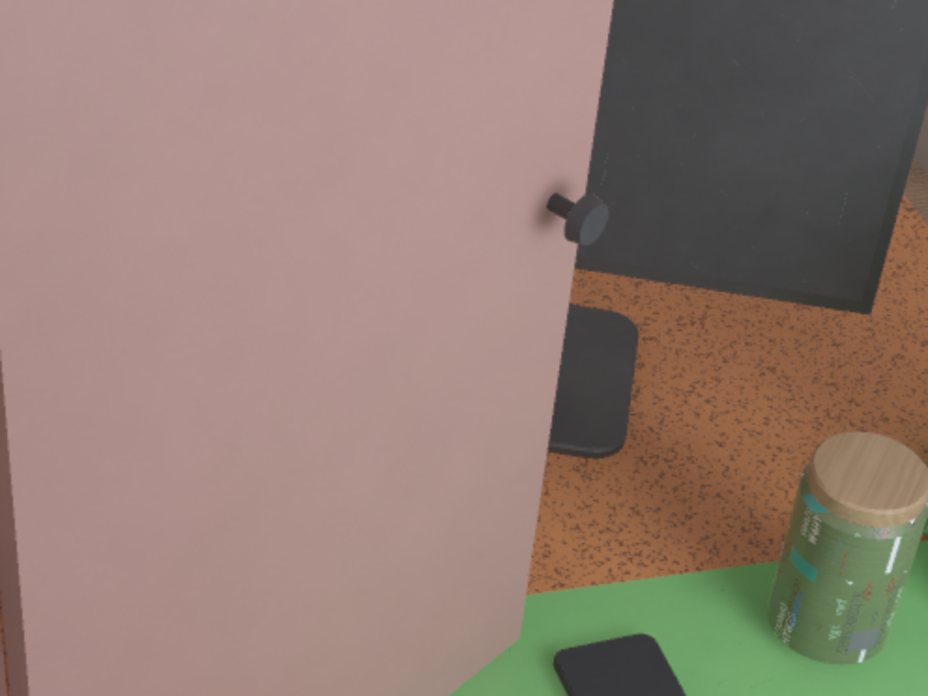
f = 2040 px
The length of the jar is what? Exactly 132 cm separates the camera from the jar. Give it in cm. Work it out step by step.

Depth = 132.0 cm (as stated)
Edges: (812, 659), (883, 436)
Span in the image = sqrt((883 - 812)**2 + (659 - 436)**2) = 234 px
Physical span = depth * span in the image / focal length = 132.0 * 234 / 2040 = 15.1 cm
